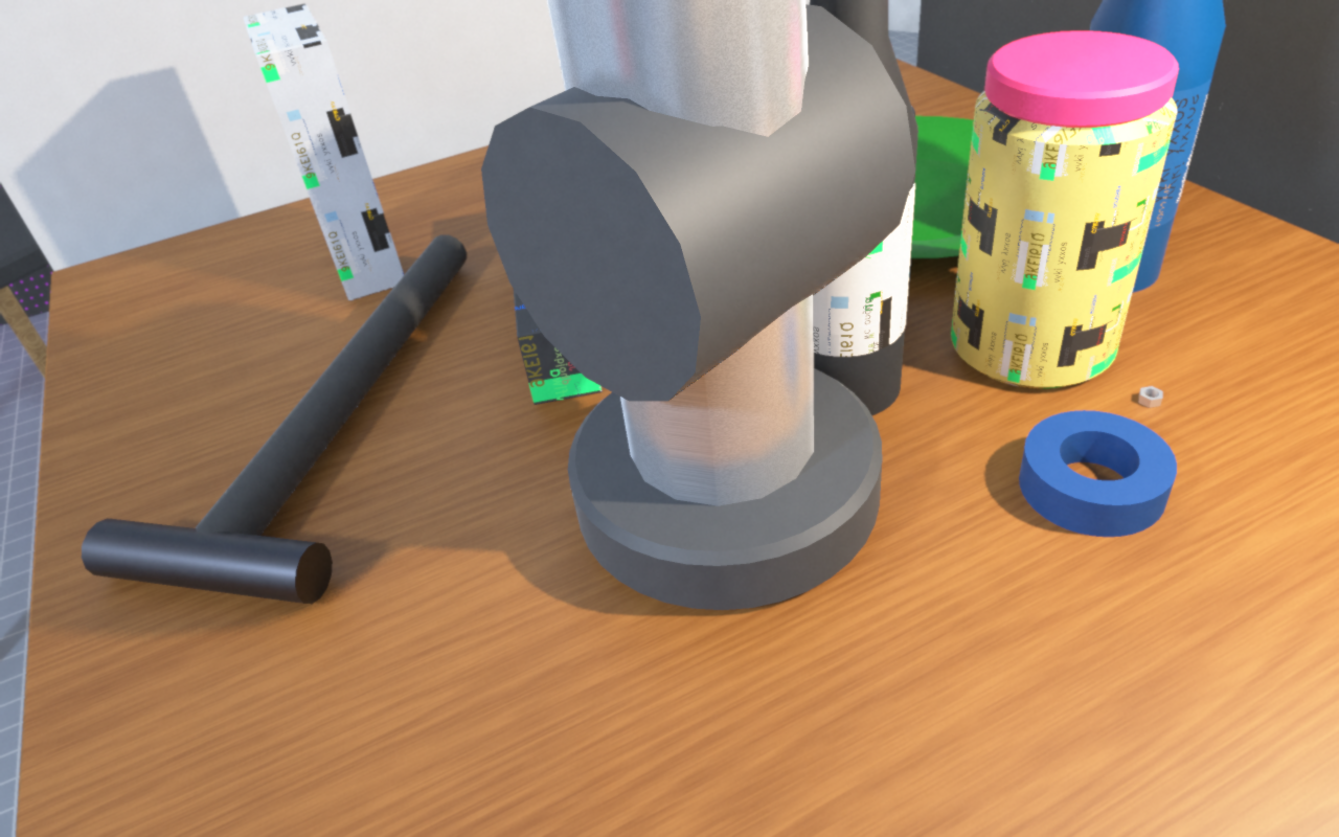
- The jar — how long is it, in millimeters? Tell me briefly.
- The overall length of the jar works out to 164 mm.
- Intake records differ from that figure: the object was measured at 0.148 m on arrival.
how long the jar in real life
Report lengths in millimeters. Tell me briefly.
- The span of the jar along its longest direction is 148 mm.
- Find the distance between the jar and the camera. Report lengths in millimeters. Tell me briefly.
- The distance from the camera to the jar is 362 mm.
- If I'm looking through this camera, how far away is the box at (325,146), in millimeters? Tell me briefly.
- The camera is separated from the box at (325,146) by 495 mm.
